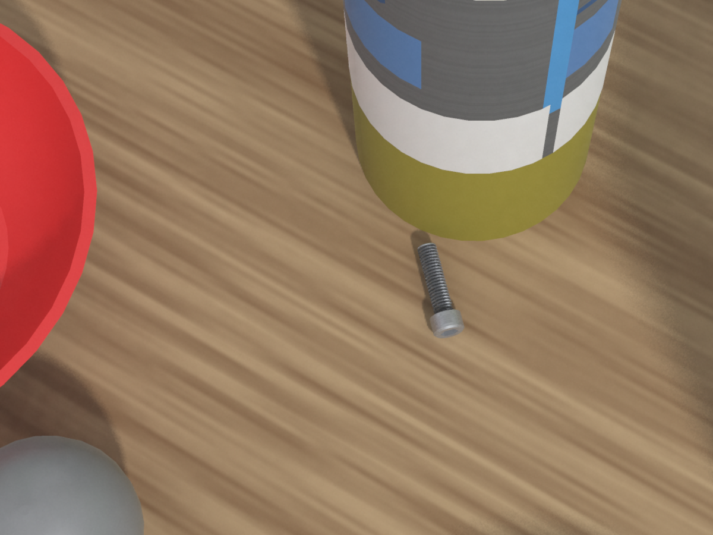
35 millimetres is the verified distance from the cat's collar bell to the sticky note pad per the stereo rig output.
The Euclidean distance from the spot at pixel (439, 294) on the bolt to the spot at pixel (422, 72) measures 79 millimetres.
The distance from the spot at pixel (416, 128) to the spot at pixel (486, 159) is 18 millimetres.
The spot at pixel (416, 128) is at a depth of 349 millimetres.
